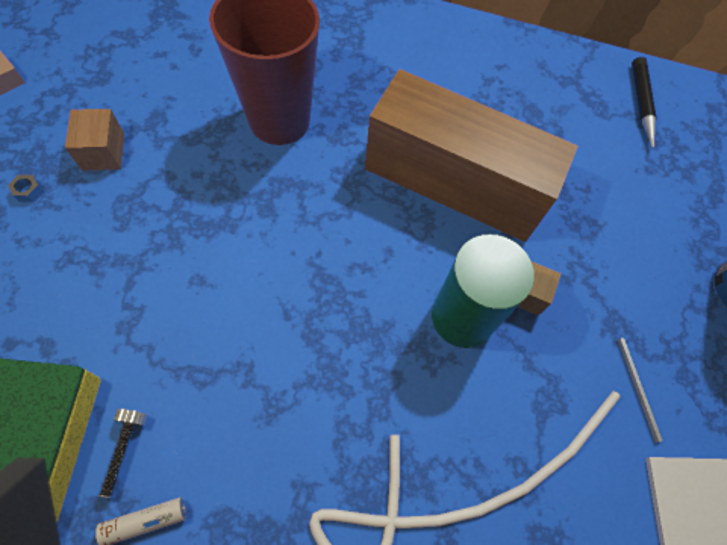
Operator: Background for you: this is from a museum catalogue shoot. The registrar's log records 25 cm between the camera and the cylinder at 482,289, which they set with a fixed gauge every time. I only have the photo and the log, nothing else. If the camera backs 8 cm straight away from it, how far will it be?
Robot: 33 cm
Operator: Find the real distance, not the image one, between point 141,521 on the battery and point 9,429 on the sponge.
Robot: 7.5 cm
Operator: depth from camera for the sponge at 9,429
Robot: 25.6 cm
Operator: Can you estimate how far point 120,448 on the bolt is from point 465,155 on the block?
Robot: 23.8 cm
